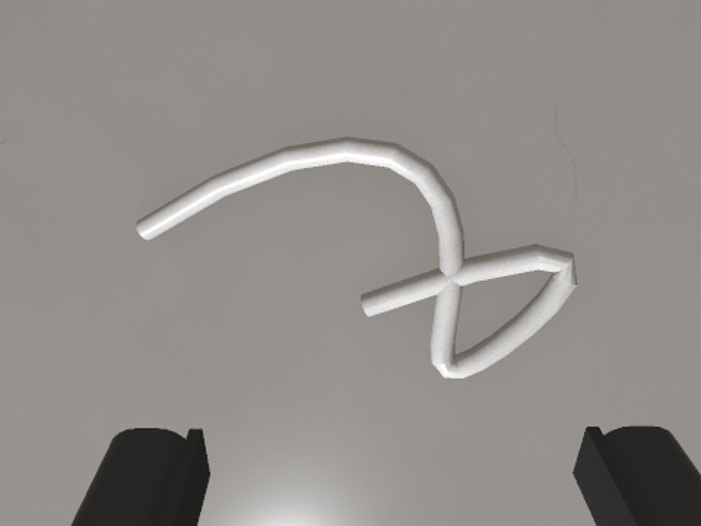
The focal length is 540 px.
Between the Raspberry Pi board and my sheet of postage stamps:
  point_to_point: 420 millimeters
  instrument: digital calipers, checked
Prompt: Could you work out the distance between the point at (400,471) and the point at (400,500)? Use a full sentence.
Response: From the point at (400,471) to the point at (400,500) it is 10 millimeters.

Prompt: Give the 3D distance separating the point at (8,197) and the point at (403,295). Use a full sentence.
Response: The direct distance between the point at (8,197) and the point at (403,295) works out to 133 millimeters.

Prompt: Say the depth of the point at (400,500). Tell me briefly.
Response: The camera depth at the point at (400,500) is 170 millimeters.

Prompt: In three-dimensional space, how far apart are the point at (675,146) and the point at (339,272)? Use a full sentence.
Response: The straight-line distance between the point at (675,146) and the point at (339,272) is 93 millimeters.

